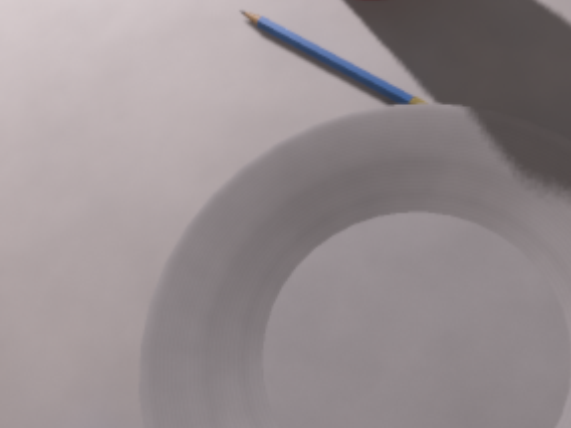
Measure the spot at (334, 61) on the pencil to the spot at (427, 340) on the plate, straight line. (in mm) About 148 mm.
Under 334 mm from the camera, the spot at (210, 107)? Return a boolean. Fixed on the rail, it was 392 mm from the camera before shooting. false
